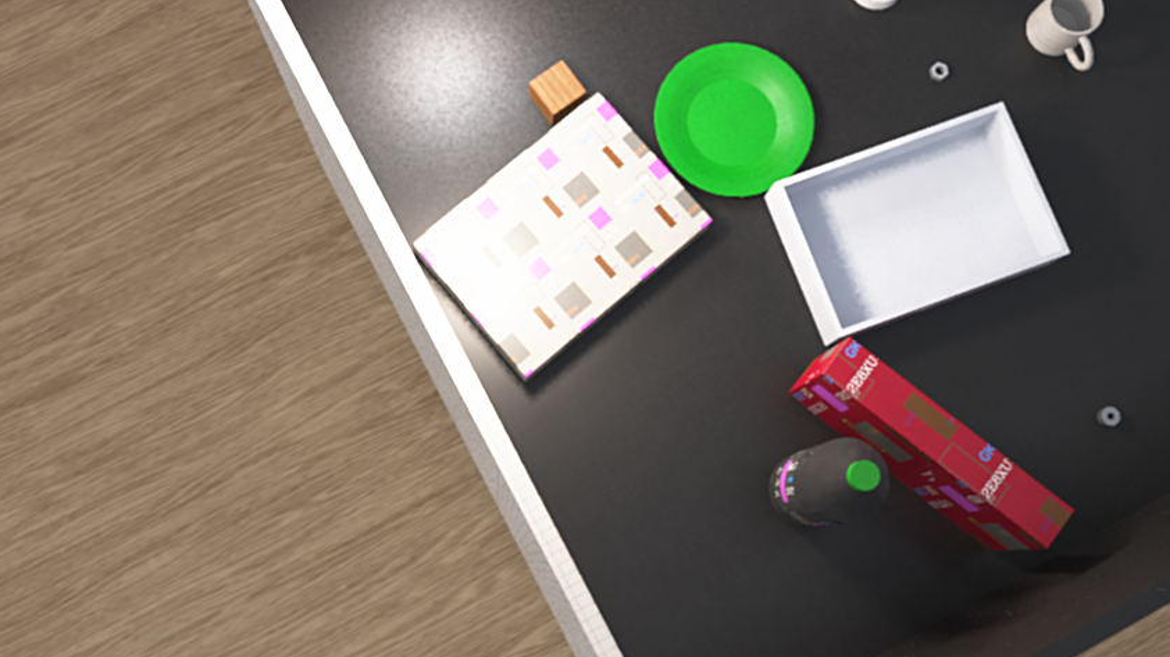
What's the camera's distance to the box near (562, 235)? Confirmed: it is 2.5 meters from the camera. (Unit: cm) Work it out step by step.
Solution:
Distance from the camera ≈ 250.0 cm (your figure)
Answer: 250.0 cm
